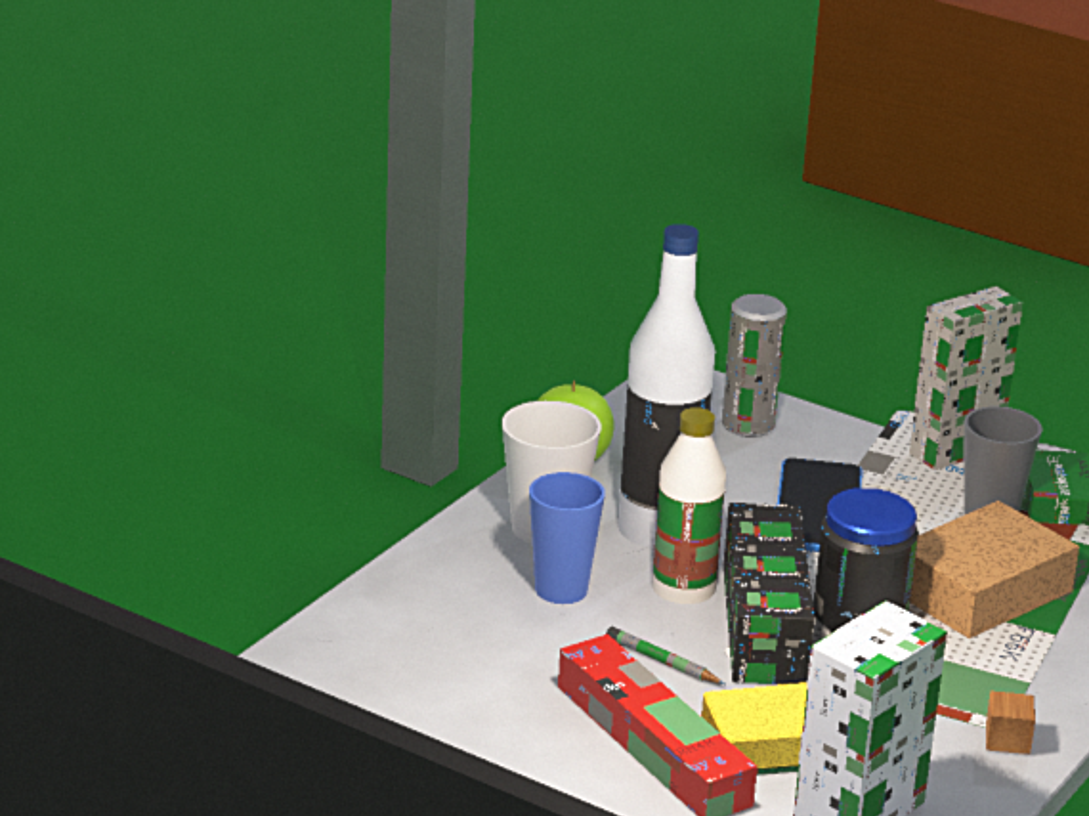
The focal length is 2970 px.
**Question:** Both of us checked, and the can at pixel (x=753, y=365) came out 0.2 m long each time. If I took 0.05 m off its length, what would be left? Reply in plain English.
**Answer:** That would be 0.15 m.

